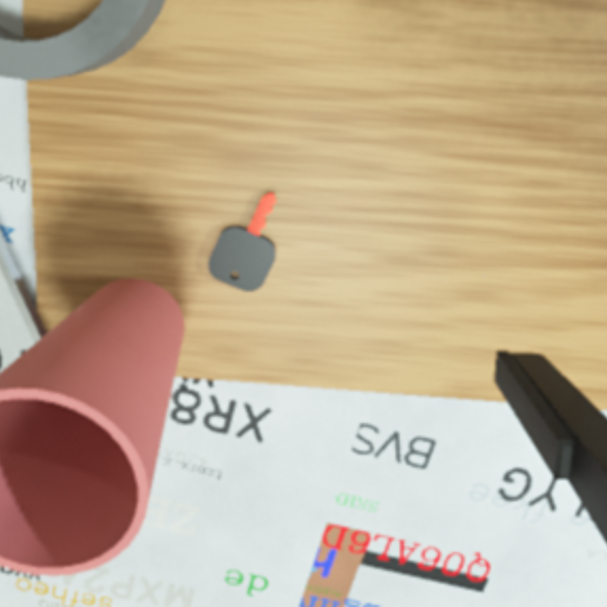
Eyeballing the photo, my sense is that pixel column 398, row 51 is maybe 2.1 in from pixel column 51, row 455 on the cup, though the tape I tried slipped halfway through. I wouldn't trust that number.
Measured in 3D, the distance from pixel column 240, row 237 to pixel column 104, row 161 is 2.6 in.
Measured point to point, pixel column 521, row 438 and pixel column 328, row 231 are 5.5 in apart.
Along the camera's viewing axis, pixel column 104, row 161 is 9.3 in out.
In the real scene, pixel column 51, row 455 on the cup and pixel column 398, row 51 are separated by 7.9 in, point to point.
